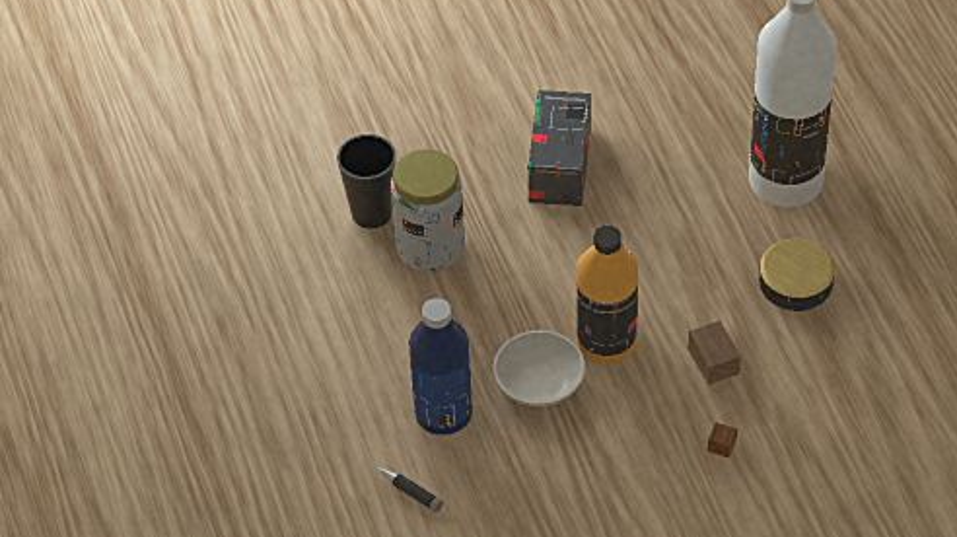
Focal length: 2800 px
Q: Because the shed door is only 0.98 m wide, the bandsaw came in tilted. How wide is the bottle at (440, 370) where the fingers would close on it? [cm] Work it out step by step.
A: Depth ~ 299.0 cm
Endpoints: (410, 369), (469, 364)
Size in the image = sqrt((469 - 410)**2 + (369 - 364)**2) = 59 px
Physical size = depth * size in the image / focal length = 299.0 * 59 / 2800 = 6.3 cm
